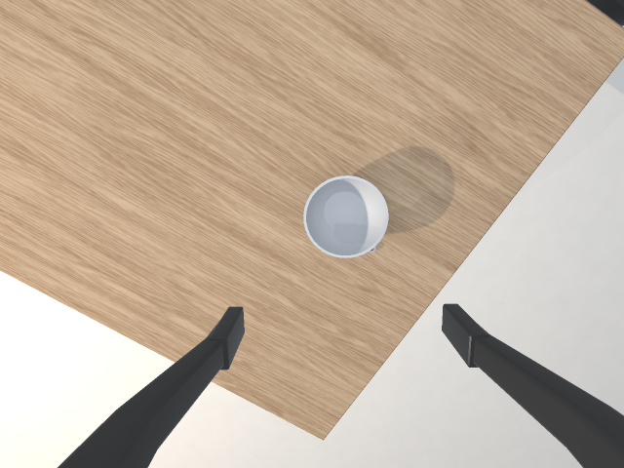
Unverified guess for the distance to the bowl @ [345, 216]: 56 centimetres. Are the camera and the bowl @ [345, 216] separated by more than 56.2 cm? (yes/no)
no

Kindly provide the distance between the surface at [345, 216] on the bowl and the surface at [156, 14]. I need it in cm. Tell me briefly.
About 29.5 cm apart.

